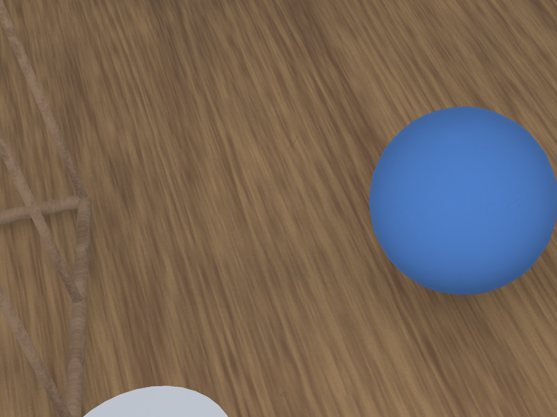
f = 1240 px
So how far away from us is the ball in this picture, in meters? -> approx. 0.335 meters
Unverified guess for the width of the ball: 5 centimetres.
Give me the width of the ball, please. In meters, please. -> approx. 0.053 meters
